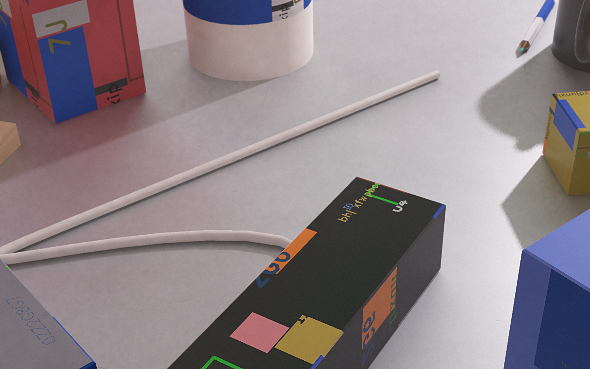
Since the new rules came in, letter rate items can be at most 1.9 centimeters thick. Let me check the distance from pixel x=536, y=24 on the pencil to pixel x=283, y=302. roughly 36.7 centimeters
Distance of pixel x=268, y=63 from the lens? roughly 56.4 centimeters
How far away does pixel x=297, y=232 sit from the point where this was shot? roughly 43.3 centimeters
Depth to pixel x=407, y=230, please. roughly 36.8 centimeters
